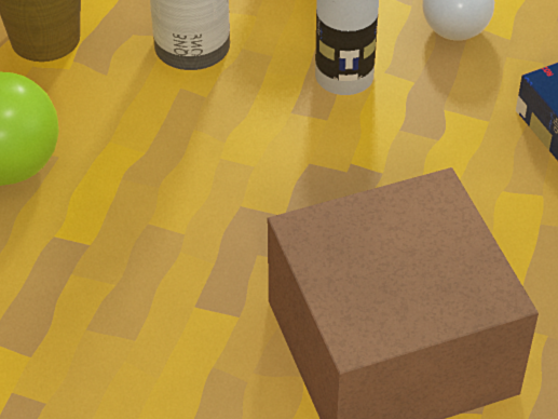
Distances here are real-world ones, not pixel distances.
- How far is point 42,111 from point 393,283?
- Close to 29.1 cm.
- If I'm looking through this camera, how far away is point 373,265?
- Maybe 84.8 cm.
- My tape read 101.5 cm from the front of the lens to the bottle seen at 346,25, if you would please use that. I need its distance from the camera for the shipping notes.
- According to the information above, 101.5 cm.
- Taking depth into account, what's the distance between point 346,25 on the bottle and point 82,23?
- It comes to 23.4 cm.
